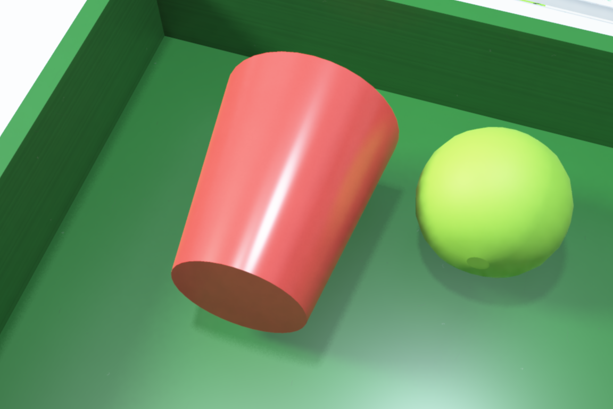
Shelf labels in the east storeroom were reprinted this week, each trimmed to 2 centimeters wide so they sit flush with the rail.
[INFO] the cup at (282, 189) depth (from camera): 35 centimeters
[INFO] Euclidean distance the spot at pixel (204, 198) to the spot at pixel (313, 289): 6 centimeters
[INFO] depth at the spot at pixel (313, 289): 35 centimeters
